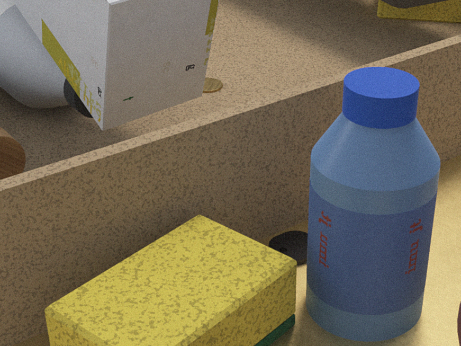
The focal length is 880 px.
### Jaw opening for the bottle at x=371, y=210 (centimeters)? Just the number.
5.2

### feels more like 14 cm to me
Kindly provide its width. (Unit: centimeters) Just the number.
5.2

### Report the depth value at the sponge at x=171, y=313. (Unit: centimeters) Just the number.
34.3

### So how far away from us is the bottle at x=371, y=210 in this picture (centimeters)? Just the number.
35.1

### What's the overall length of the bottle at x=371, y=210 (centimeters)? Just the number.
11.9

